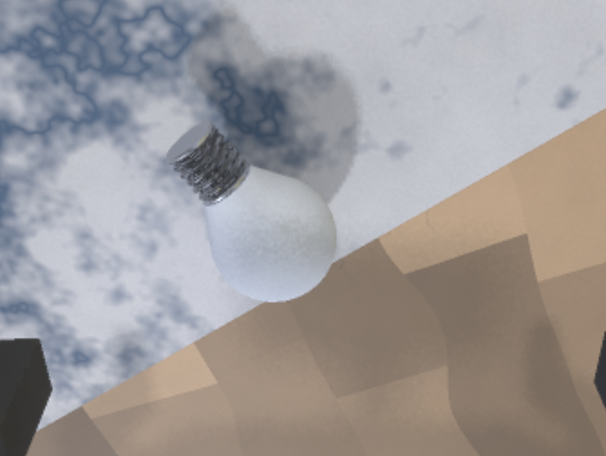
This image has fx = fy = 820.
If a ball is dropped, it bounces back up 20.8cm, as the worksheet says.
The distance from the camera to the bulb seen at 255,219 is 18.3cm.
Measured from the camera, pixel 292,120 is 19.9cm away.
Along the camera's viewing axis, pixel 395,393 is 24.7cm out.
